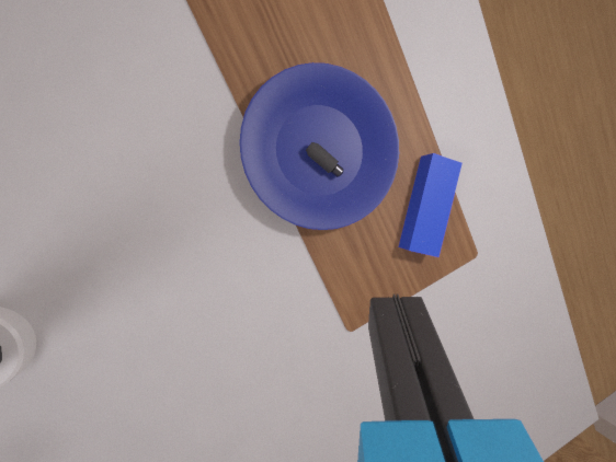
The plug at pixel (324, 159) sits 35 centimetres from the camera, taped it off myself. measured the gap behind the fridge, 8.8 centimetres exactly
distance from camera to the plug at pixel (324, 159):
35 centimetres
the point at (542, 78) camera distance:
110.8 centimetres
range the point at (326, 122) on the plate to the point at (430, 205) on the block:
16.9 centimetres
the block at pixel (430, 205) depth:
37.7 centimetres
